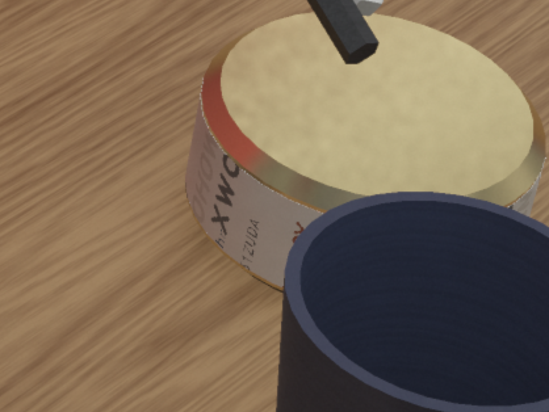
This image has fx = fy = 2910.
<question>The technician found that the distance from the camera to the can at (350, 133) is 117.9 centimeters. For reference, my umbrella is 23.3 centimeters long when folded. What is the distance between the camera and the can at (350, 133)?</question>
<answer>117.9 centimeters.</answer>
